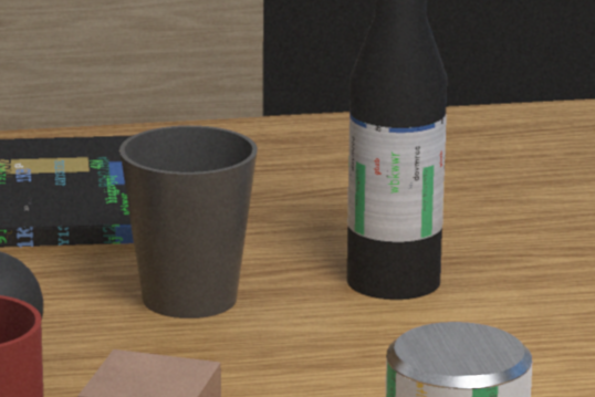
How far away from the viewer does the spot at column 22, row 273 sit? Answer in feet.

5.2 feet

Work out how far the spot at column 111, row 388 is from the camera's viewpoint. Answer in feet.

4.7 feet

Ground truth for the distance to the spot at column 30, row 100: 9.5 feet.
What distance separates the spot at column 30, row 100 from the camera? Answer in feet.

9.5 feet

